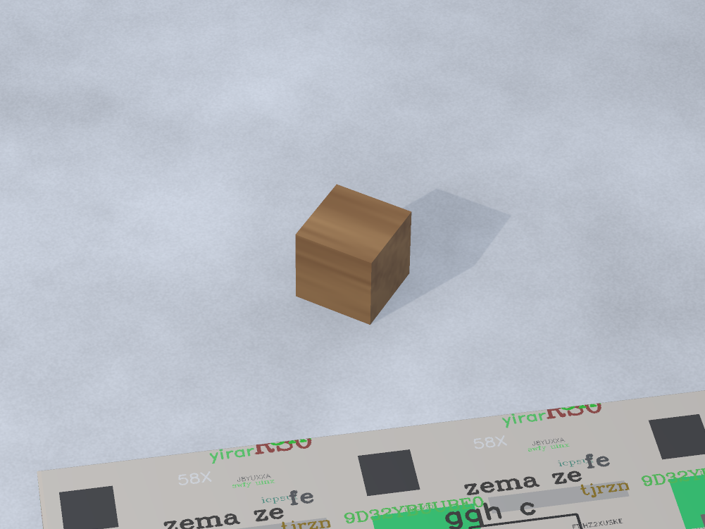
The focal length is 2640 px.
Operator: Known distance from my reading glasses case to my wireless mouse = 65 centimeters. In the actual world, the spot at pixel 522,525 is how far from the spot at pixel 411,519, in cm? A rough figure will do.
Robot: 2
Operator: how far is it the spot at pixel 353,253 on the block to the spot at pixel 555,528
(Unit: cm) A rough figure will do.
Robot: 17
